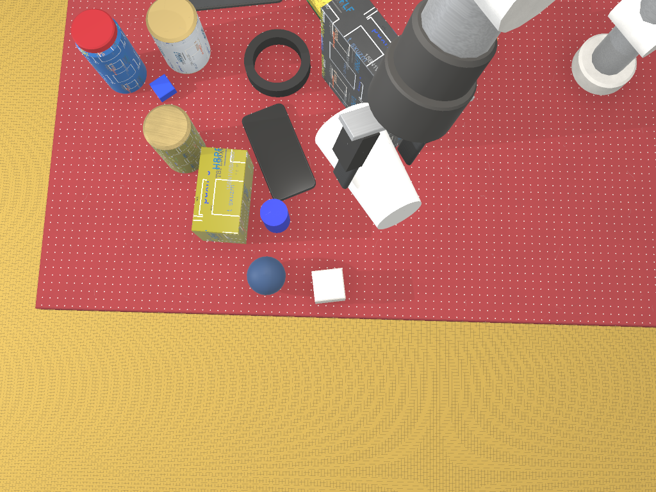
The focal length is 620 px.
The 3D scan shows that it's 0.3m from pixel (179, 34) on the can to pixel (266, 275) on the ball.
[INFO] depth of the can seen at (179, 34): 0.72m.
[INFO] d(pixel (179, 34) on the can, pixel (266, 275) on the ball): 0.3m.
